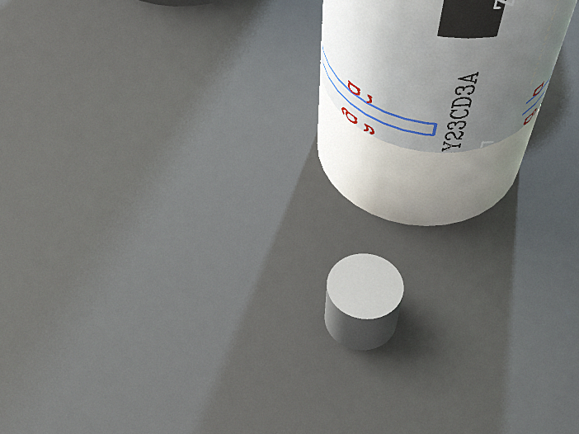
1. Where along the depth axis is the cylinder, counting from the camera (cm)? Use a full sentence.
Measured from the camera, the cylinder is 26.8cm away.
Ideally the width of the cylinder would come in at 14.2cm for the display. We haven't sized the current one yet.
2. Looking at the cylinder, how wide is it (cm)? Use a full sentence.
In reality, the cylinder is 2.3cm wide.
